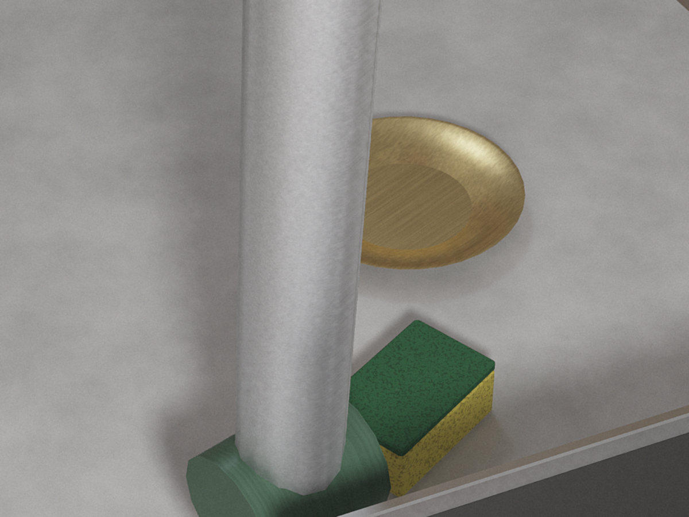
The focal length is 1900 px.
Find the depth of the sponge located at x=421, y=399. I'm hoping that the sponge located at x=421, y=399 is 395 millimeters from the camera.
Roughly 1077 millimeters.
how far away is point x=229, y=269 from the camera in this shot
It's roughly 1220 millimeters from the lens.
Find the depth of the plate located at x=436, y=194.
It's roughly 1269 millimeters from the lens.
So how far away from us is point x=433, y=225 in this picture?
Depth: 1245 millimeters.
